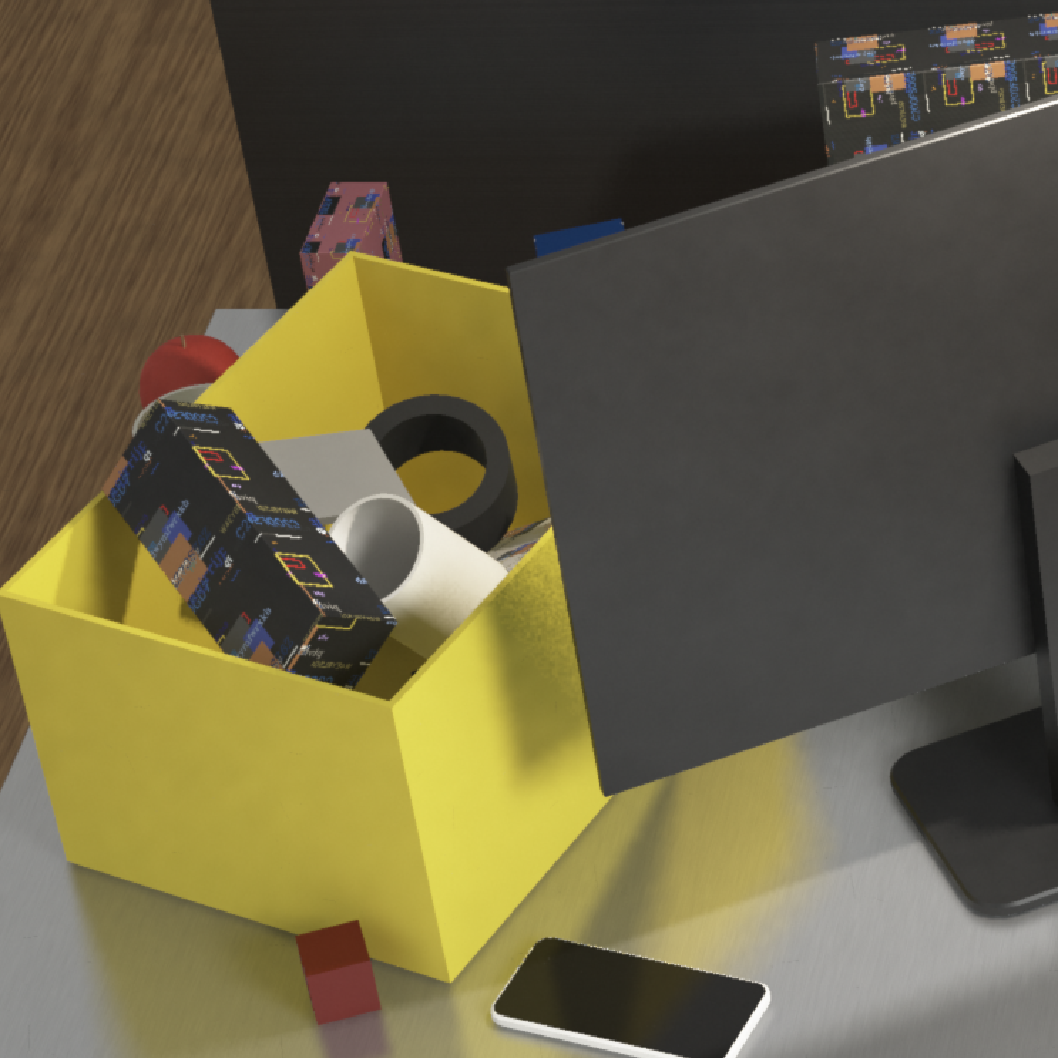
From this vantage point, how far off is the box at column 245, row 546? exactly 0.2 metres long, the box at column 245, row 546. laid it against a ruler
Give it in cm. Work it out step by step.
Real size ≈ 20.0 cm (given)
Opposite edges: (142, 421), (351, 690)
Size in the image = √((351 − 142)² + (690 − 421)²) = 341 px
Focal length ≈ 5040 px
Distance = focal length × real size ÷ size in the image = 5040 × 20.0 ÷ 341 = 295.6 cm
